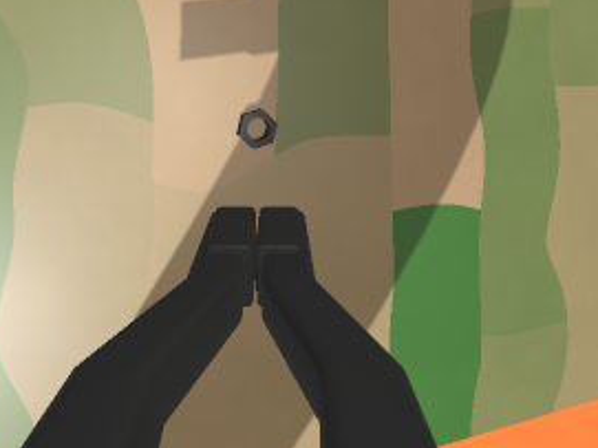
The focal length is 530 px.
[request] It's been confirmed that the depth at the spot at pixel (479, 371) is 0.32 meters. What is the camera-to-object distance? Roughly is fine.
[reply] 0.32 meters
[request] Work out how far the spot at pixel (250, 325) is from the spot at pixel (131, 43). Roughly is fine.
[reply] ~0.14 meters
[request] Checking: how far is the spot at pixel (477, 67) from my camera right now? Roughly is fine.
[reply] ~0.27 meters
